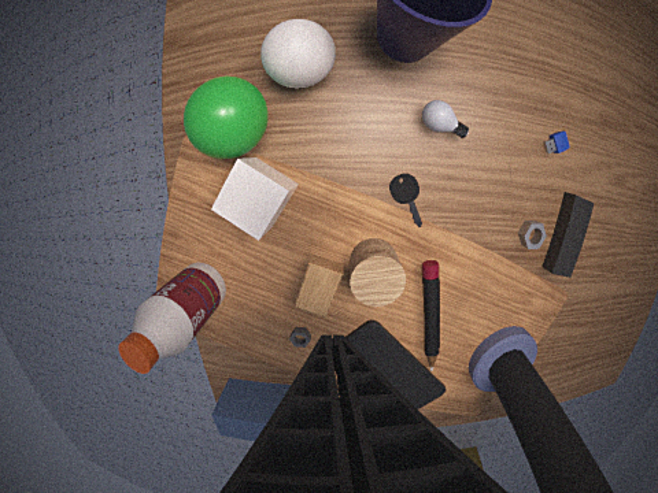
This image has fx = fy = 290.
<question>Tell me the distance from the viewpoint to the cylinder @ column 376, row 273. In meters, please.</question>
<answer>0.217</answer>
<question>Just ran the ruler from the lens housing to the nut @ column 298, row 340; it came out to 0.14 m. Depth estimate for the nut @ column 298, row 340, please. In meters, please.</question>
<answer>0.14</answer>
